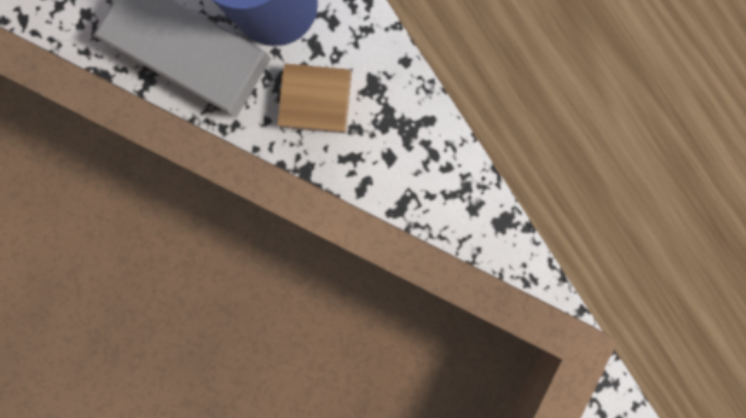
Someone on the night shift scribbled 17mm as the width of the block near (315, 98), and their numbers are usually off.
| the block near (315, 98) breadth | 23mm |
